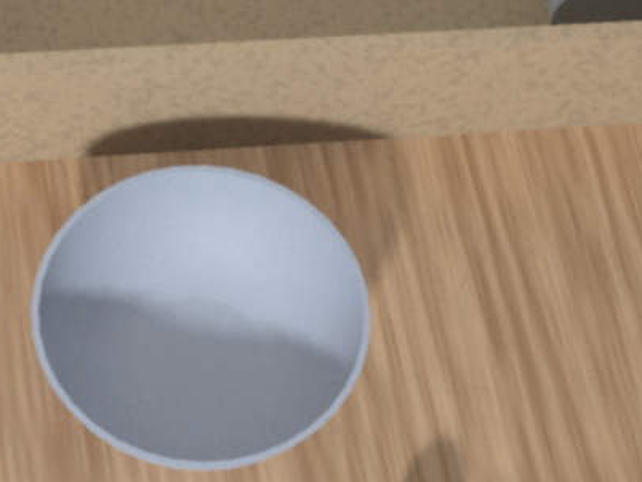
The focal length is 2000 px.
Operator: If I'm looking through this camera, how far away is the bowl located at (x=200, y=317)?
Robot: approx. 34.9 in
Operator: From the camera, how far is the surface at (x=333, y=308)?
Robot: approx. 34.2 in
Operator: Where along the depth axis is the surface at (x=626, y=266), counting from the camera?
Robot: approx. 36.5 in
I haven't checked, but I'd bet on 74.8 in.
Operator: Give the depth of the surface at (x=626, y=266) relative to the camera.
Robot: approx. 36.5 in
